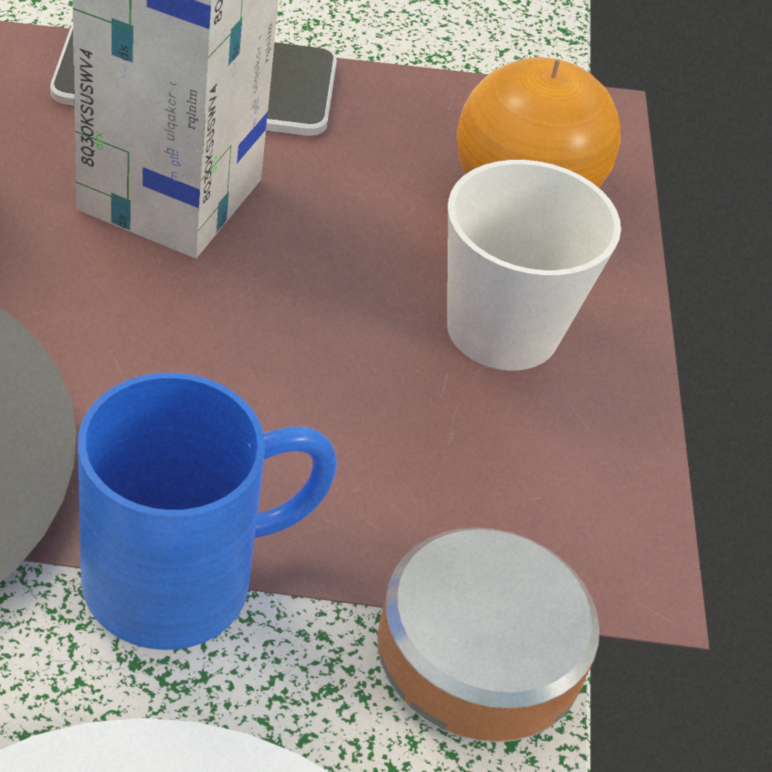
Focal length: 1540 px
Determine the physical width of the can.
roughly 8 cm

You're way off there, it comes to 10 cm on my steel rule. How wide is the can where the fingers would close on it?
10 cm wide.

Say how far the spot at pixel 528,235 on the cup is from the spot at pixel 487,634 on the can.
I get 28 cm.

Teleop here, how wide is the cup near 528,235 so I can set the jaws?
9 cm

